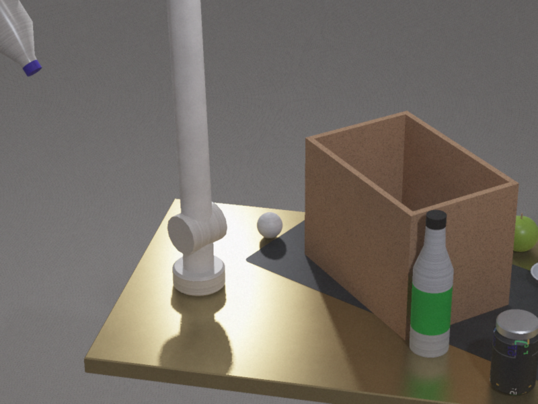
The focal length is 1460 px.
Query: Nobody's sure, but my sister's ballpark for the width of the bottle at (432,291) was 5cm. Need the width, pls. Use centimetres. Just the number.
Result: 6
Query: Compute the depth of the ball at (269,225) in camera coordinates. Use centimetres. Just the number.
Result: 249
